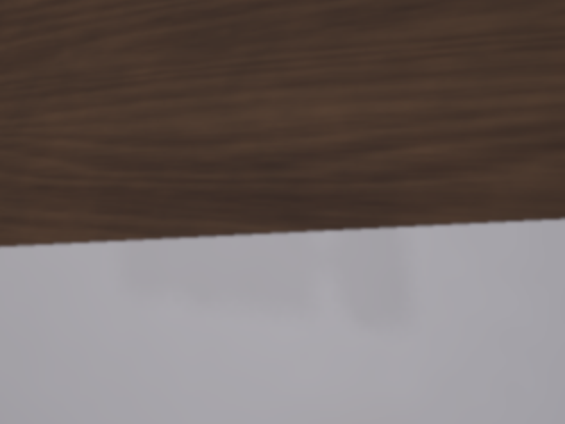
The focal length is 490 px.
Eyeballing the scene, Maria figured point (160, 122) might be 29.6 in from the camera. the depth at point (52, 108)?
Roughly 20.4 in

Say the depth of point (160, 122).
Roughly 17.5 in

